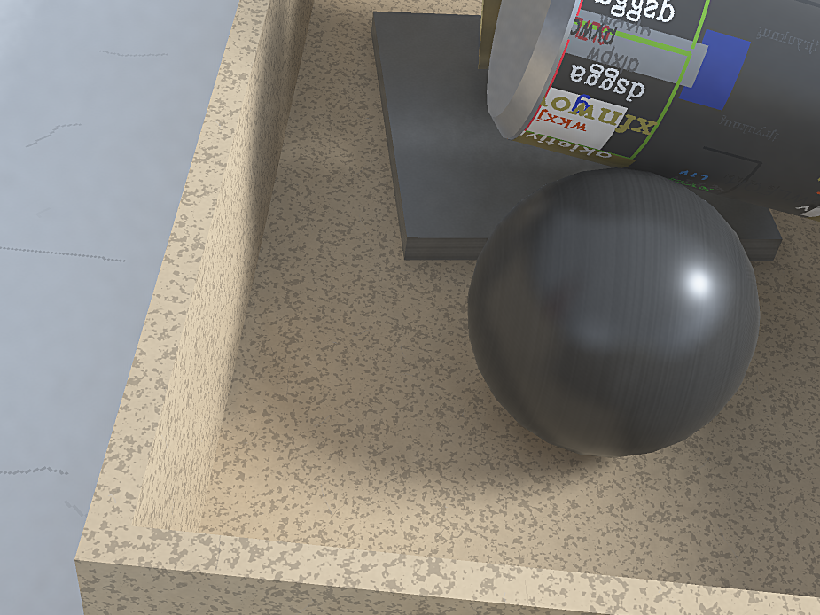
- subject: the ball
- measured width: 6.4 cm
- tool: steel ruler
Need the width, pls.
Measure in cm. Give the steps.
Actual size = 6.4 cm (from the question)
So the width is 6.4 cm.
